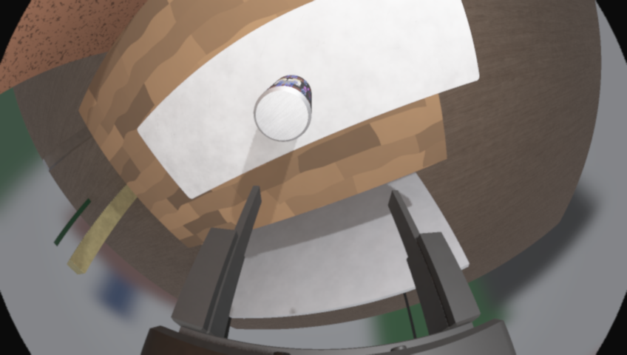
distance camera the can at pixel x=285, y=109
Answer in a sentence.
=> Along the camera's viewing axis, the can at pixel x=285, y=109 is 8.4 in out.
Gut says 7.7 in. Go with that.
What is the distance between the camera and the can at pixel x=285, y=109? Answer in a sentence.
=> The distance between the lens and the can at pixel x=285, y=109 is 8.4 in.
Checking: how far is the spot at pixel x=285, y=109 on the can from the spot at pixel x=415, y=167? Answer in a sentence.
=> The straight-line distance between the spot at pixel x=285, y=109 on the can and the spot at pixel x=415, y=167 is 12.3 in.
